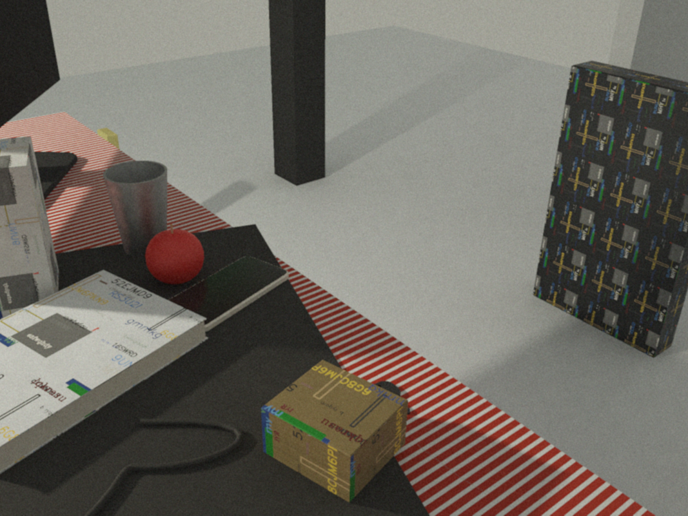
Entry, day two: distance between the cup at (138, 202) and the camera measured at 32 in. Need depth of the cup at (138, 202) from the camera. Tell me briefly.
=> 32 in.
